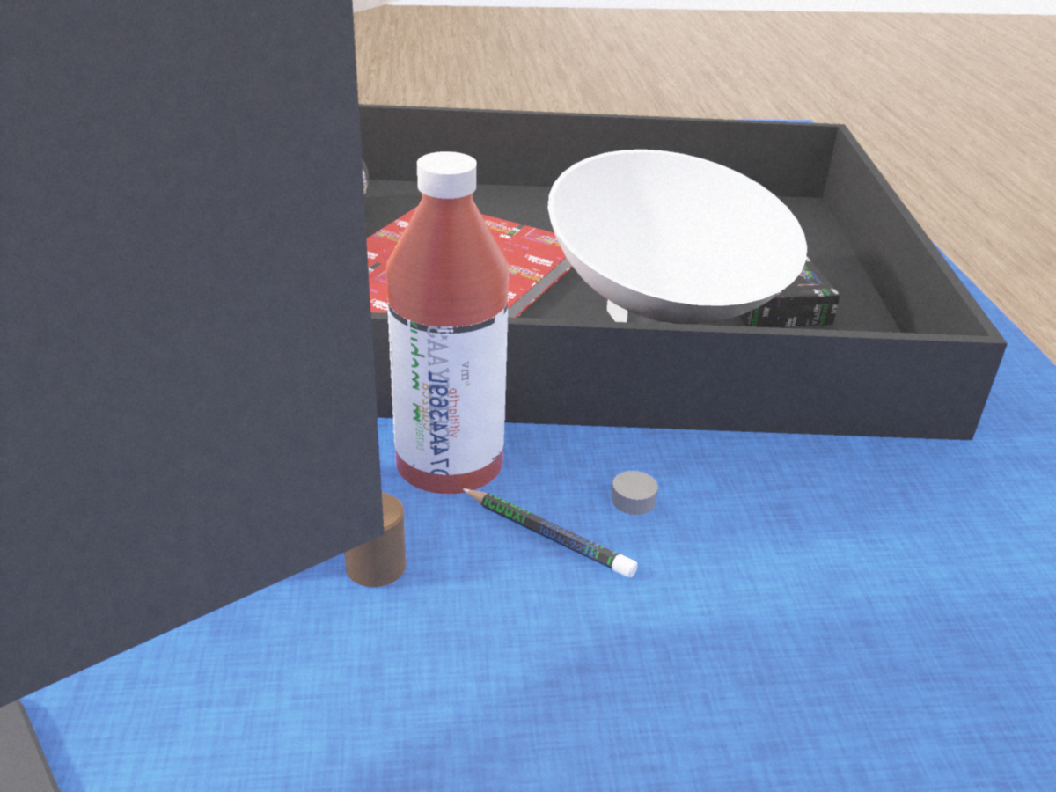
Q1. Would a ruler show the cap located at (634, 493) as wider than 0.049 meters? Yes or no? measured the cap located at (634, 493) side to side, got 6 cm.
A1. Yes.

